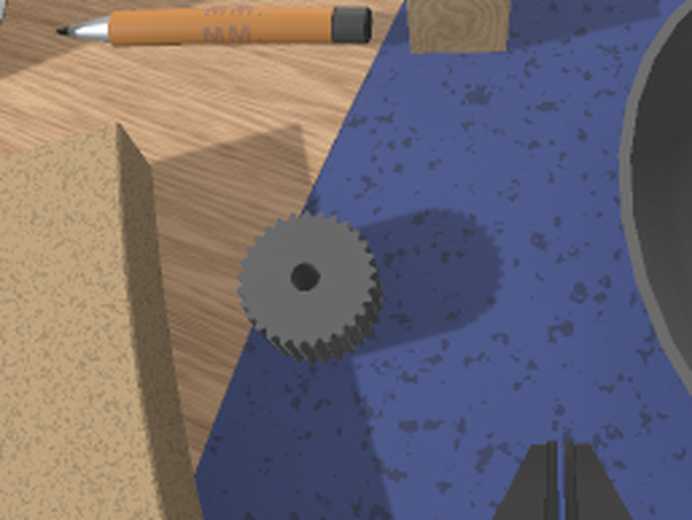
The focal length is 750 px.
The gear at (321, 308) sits 19.4 centimeters from the camera.
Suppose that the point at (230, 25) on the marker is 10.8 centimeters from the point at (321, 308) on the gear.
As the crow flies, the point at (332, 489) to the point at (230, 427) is 3.4 centimeters.
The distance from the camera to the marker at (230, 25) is 24.3 centimeters.
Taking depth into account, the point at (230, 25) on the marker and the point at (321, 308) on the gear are 10.8 centimeters apart.
